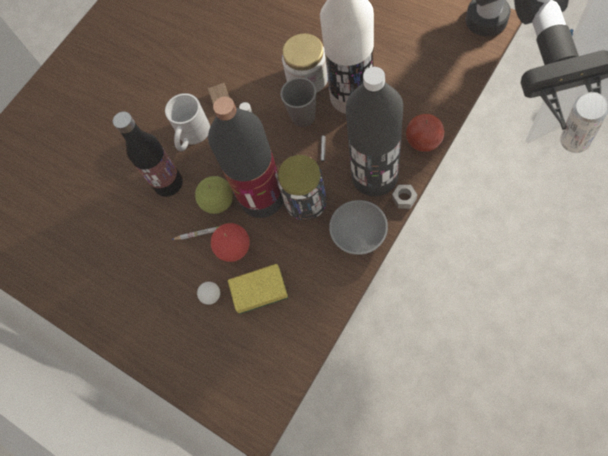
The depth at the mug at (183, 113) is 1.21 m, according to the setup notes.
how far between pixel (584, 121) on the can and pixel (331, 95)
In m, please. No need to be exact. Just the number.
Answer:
0.46
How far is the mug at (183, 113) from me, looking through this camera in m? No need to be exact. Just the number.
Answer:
1.21
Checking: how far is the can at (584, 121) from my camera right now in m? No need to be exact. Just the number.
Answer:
0.95
